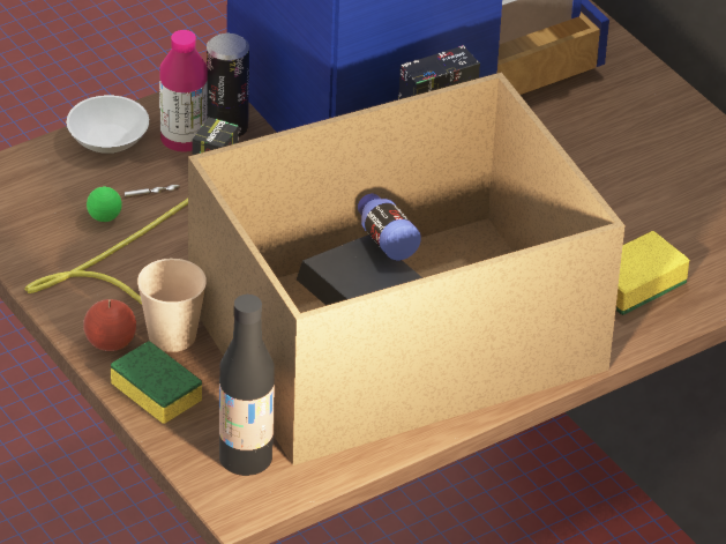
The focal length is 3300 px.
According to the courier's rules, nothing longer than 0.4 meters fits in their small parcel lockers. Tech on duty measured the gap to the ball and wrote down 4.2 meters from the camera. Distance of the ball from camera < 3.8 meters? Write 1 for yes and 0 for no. 0
